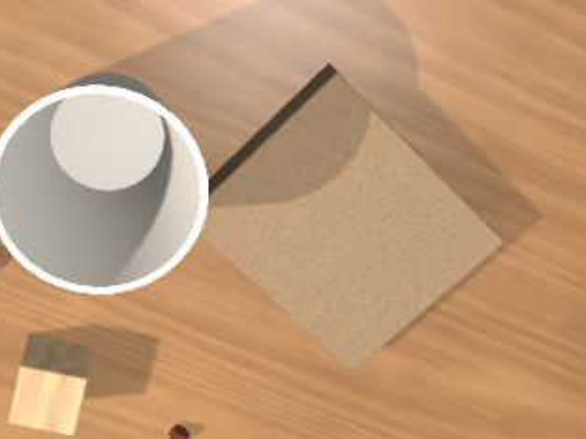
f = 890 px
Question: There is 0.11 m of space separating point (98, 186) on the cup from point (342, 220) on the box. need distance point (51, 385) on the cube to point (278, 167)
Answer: I get 0.143 m.

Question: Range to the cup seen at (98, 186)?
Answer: Depth: 0.395 m.

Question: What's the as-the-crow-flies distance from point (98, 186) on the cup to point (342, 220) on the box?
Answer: Based on your figure, 0.11 m.

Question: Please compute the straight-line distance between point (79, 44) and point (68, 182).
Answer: It comes to 0.062 m.

